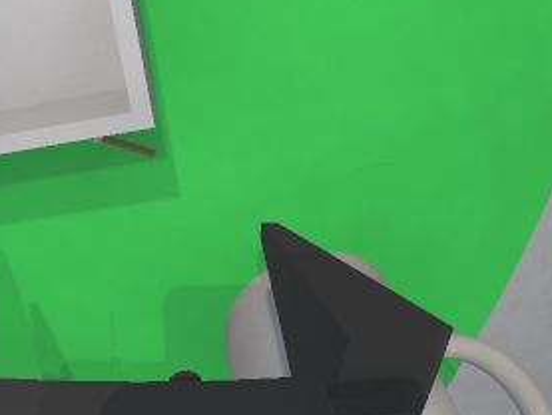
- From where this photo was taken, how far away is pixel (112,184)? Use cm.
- ~19.1 cm.
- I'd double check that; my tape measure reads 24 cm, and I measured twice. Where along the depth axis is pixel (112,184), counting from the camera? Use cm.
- 24 cm.
